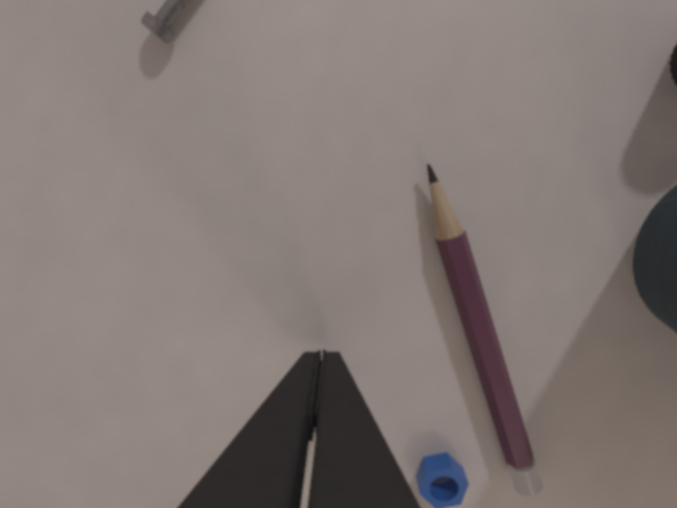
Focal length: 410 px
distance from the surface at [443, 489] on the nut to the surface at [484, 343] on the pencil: 2.5 inches
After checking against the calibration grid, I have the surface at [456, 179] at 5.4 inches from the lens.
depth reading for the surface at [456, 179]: 5.4 inches
